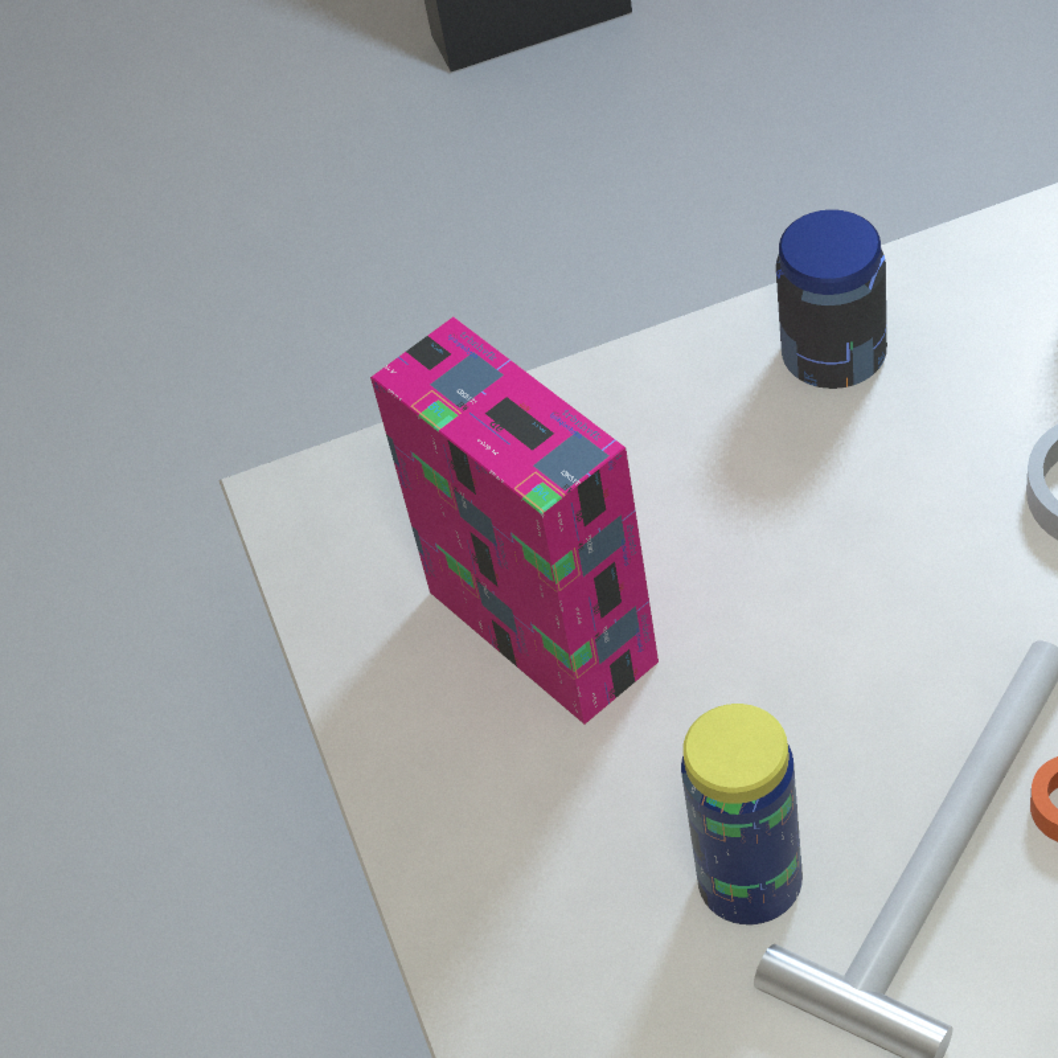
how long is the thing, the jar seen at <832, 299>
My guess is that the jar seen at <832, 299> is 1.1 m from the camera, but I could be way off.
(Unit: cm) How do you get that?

Depth ≈ 157.2 cm
Opposite edges: (829, 209), (833, 388)
Size in the image = √((833 − 829)² + (388 − 209)²) = 179 px
Focal length ≈ 2370 px
True size = depth × size in the image ÷ focal length = 157.2 × 179 ÷ 2370 = 11.9 cm
